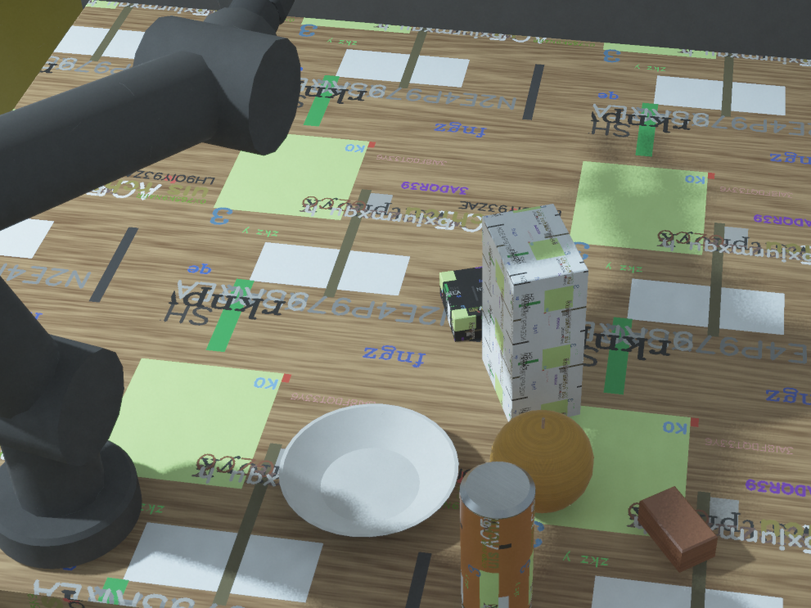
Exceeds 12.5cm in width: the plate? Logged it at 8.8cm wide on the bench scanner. no
